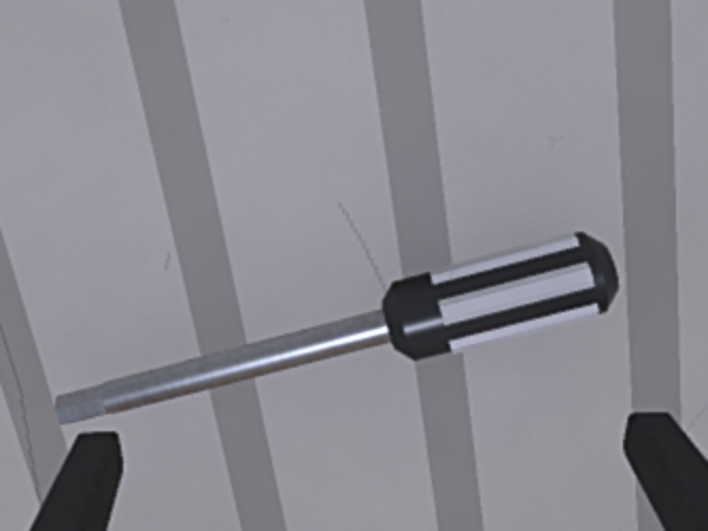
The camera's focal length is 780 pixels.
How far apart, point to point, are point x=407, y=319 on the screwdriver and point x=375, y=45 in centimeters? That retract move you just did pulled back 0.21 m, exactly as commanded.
4.8
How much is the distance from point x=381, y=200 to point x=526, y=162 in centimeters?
2.7
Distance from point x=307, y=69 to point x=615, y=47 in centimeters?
5.4
